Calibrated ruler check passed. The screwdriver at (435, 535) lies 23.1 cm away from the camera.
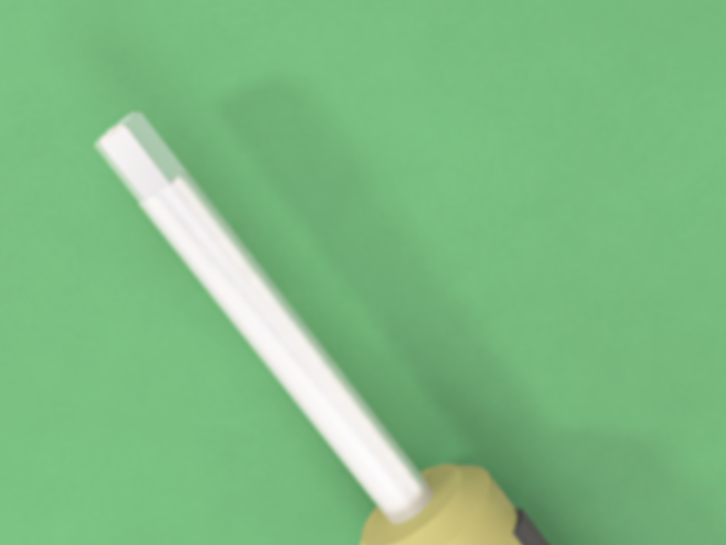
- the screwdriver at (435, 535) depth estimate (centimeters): 23.1
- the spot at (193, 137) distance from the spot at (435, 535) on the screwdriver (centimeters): 7.9
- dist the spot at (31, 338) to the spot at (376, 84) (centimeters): 7.7
